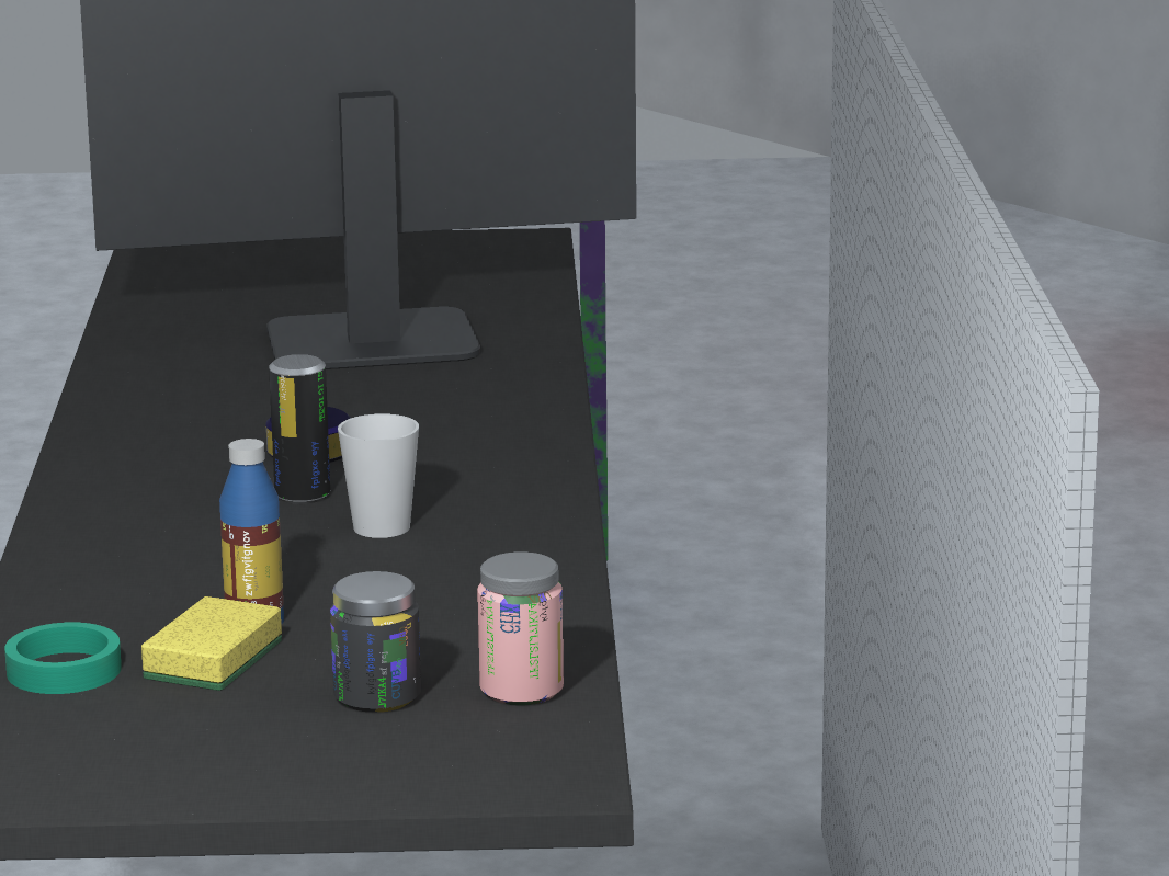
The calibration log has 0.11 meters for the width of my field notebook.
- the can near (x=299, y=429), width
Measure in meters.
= 0.05
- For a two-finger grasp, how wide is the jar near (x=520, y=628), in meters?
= 0.07
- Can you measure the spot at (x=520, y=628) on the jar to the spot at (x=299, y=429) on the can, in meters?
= 0.52
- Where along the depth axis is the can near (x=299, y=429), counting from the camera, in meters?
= 3.07
